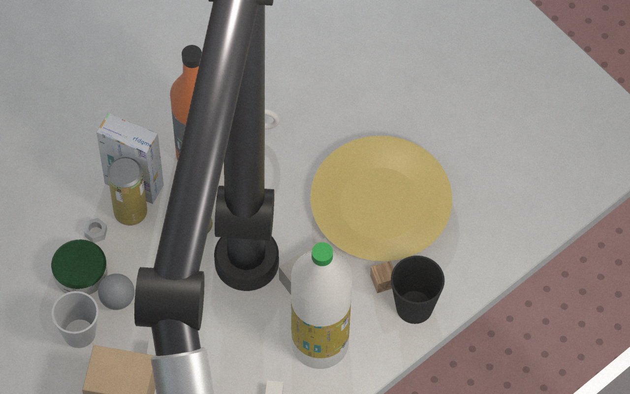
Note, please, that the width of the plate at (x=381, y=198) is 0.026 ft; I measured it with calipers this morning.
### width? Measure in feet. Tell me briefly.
It looks closer to 0.7 ft, so I'd double-check that 0.026 ft.

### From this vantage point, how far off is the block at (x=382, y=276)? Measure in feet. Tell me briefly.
It's 10.8 ft away.

